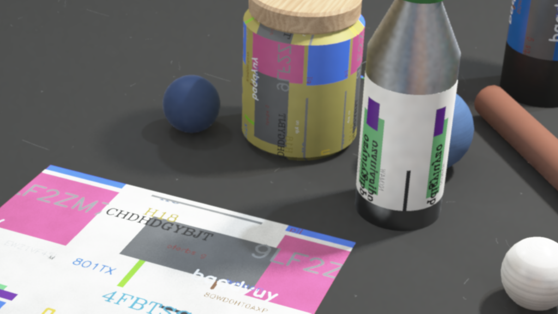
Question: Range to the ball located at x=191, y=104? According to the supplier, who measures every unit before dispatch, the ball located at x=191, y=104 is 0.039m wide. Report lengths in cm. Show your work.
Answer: Real size = 3.9 cm (your figure)
Edge pixels: (162, 103), (220, 103)
Size in pixels = 220 − 162 = 58 px
Focal length ≈ 1040 px
Depth = focal length × real size / size in pixels = 1040 × 3.9 / 58 = 69.9 cm
